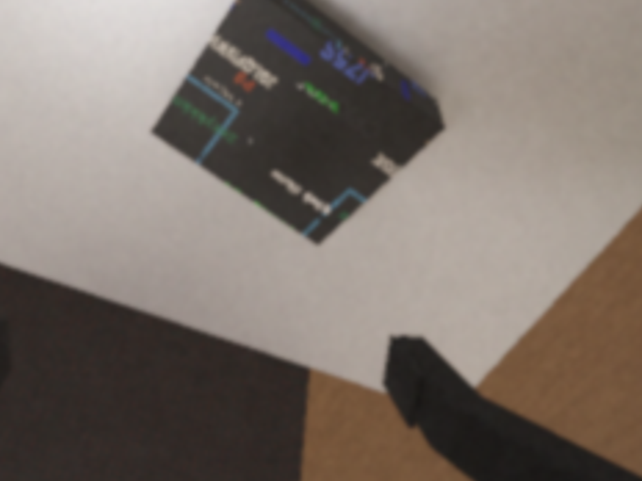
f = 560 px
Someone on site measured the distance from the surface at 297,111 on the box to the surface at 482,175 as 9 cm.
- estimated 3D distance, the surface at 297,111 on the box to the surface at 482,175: 9 cm
